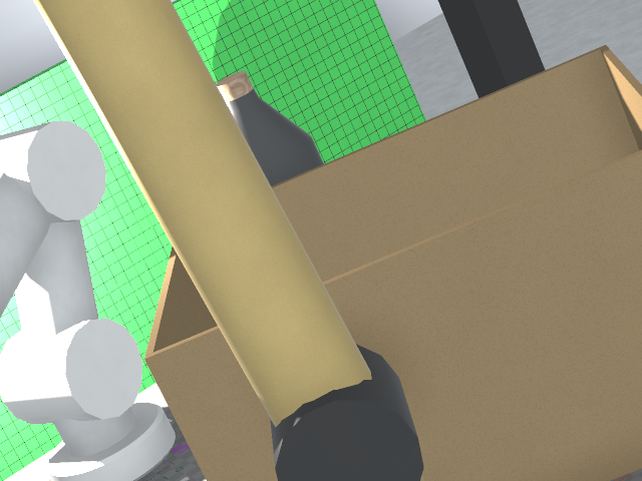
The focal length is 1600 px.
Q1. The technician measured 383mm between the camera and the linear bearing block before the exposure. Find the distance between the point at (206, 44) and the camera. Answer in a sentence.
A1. I'd say 1728mm.

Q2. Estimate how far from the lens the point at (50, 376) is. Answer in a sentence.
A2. The depth is 1470mm.

